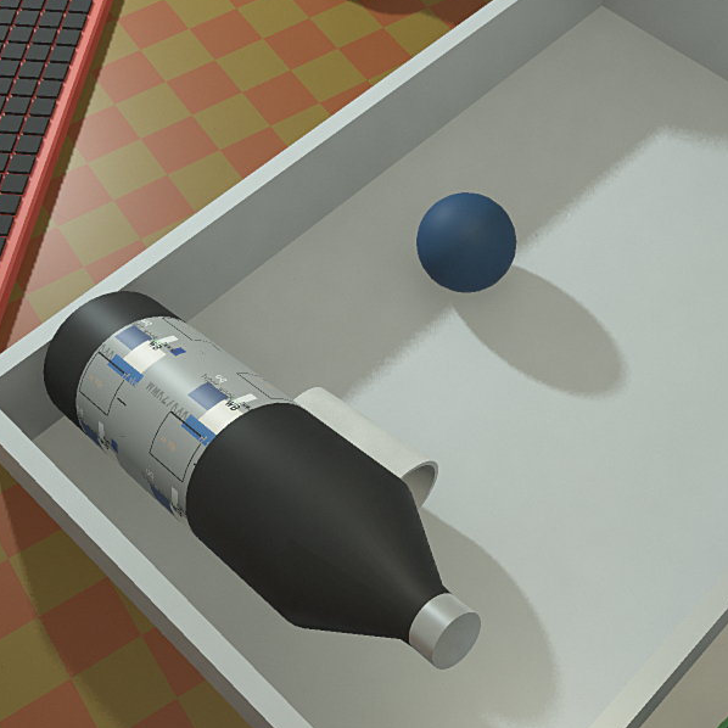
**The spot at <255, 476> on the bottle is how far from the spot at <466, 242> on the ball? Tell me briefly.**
Around 24.8 cm.

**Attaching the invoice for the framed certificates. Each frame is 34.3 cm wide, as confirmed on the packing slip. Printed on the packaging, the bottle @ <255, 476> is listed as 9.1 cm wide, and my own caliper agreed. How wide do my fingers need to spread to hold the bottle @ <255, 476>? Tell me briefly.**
9.1 cm

